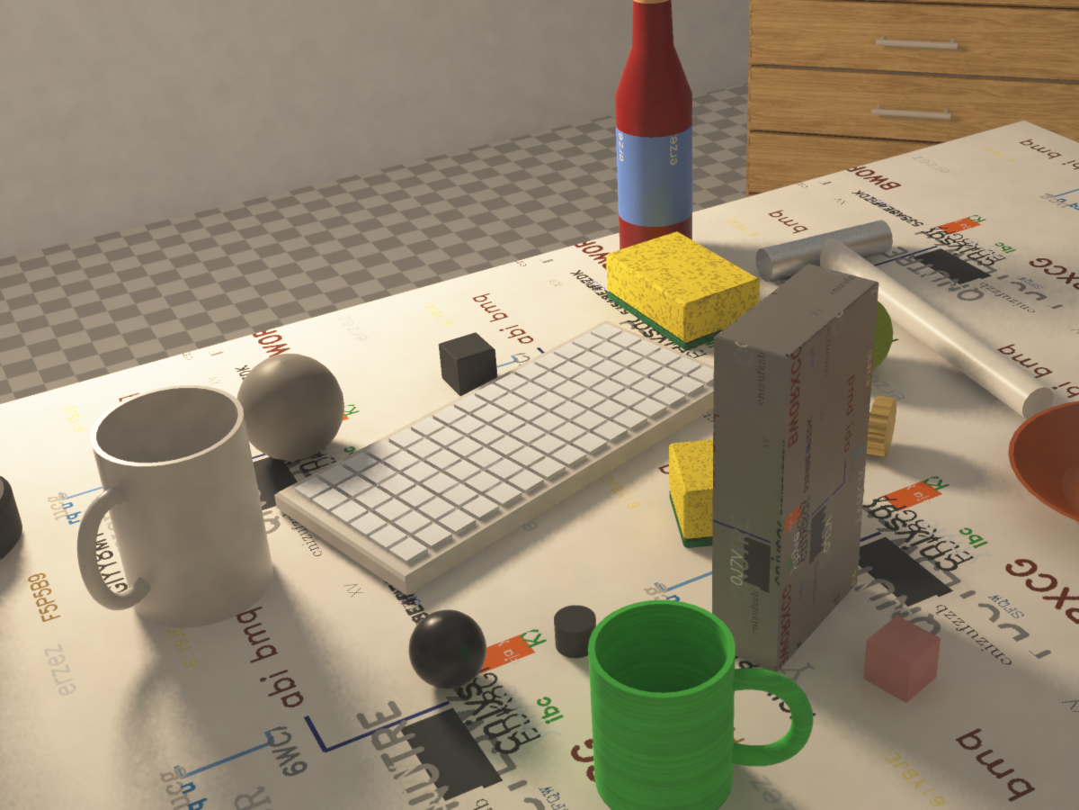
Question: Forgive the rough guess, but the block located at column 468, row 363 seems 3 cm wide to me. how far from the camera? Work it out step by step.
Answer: Actual size ≈ 4.1 cm
Opposite edges: (442, 372), (495, 355)
Size in pixels = √((495 - 442)² + (372 - 355)²) = 56 px
Focal length ≈ 1470 px
Distance from the camera = focal length · actual size / size in pixels = 1470 · 4.1 / 56 = 107.6 cm
